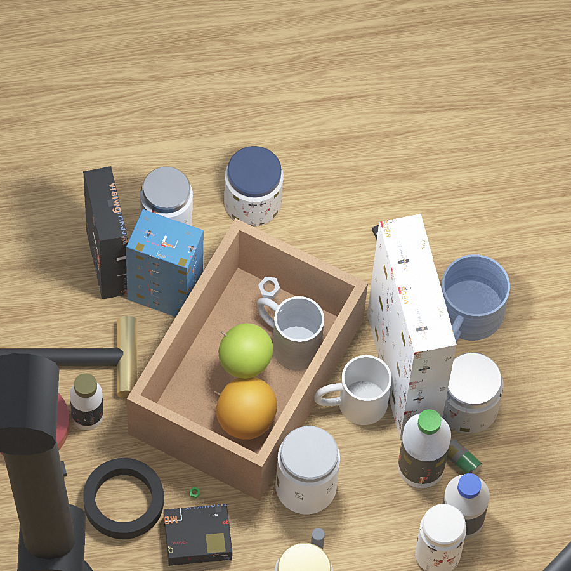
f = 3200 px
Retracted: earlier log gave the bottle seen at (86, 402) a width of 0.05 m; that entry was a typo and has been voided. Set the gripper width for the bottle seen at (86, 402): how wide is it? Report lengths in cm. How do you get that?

Distance: about 421.2 cm
Edges: (70, 402), (102, 400)
Size in the image = sqrt((102 - 70)^2 + (402 - 400)^2) = 32 px
Actual size = distance * size in the image / focal length = 421.2 * 32 / 3200 = 4.2 cm
